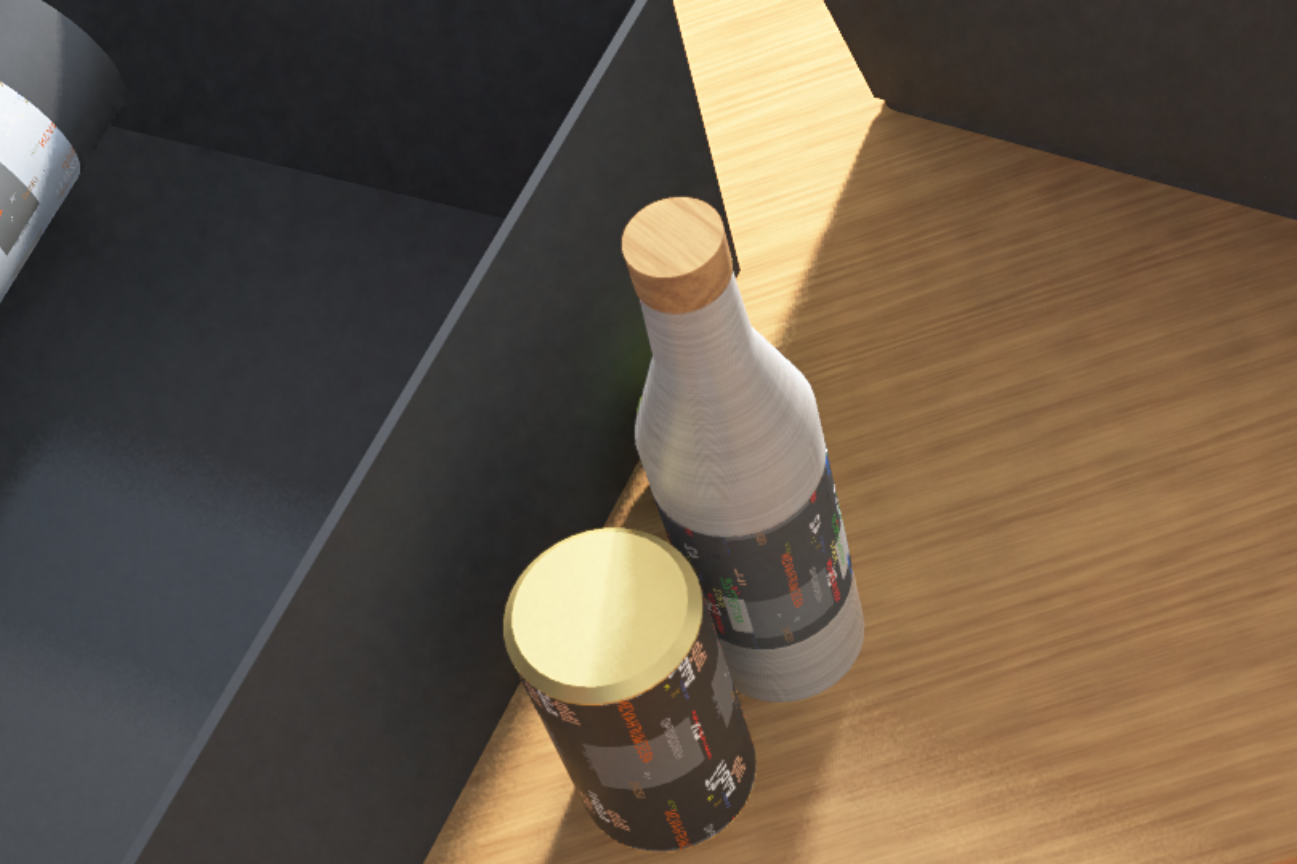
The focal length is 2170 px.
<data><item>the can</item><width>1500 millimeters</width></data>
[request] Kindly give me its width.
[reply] Roughly 64 millimeters. The 1500 millimeters figure must have the wrong number or unit.
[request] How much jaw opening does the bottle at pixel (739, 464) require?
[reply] 57 millimeters
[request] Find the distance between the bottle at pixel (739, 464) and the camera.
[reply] 684 millimeters
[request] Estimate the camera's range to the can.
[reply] 685 millimeters
